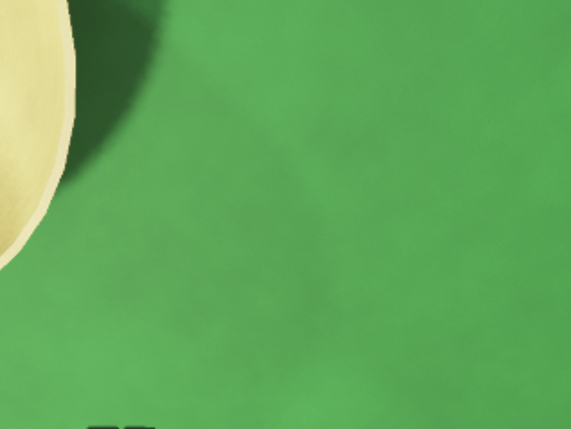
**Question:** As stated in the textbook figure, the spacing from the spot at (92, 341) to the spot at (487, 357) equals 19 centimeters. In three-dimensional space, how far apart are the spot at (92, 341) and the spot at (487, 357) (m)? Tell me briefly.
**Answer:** The spot at (92, 341) and the spot at (487, 357) are 0.19 m apart.

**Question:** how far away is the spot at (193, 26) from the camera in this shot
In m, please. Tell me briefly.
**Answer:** The depth of the spot at (193, 26) is 0.289 m.

